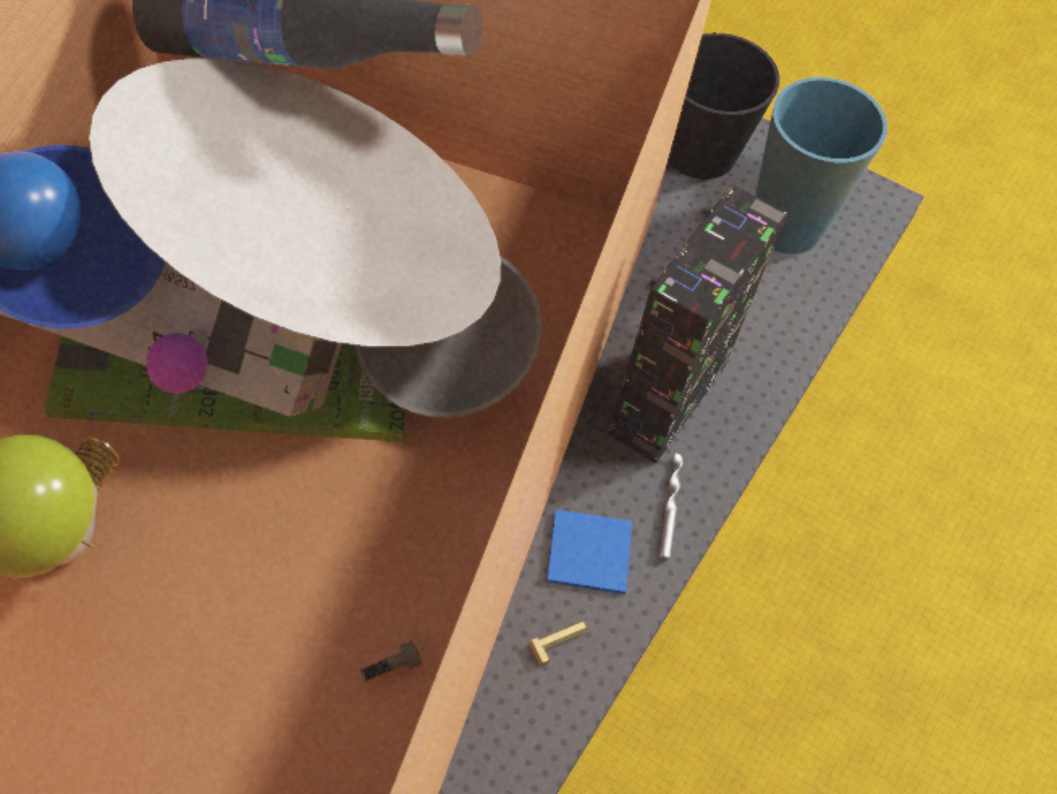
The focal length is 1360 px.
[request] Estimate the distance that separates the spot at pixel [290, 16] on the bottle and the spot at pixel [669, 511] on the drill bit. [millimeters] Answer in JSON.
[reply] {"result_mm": 388}
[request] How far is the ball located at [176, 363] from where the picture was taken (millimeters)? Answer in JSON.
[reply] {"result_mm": 782}
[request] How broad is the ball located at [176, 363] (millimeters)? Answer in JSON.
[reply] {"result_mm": 34}
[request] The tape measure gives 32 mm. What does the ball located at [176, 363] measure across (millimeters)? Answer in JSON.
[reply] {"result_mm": 32}
